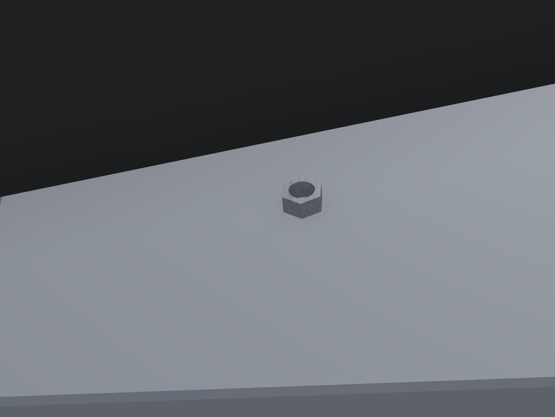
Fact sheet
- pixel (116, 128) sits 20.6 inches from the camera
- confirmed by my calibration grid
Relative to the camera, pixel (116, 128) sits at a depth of 20.6 inches.
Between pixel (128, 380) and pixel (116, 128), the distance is 4.7 inches.
